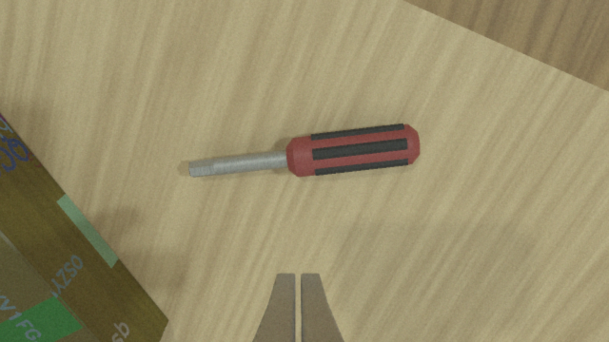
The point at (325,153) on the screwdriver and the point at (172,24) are 73 mm apart.
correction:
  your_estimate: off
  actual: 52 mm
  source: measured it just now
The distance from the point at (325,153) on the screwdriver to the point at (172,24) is 52 mm.
